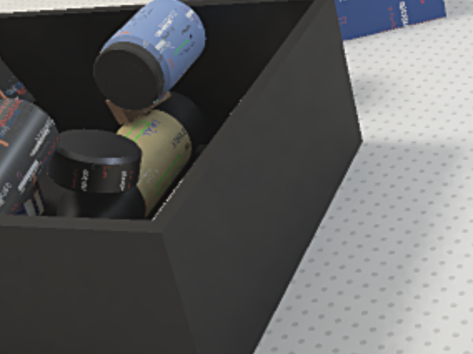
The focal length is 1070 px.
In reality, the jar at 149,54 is 0.069m wide.
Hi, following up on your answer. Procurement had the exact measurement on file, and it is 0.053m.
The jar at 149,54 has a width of 0.053m.
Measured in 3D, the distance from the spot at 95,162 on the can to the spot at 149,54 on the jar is 0.091m.
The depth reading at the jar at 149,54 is 0.766m.
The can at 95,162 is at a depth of 0.722m.
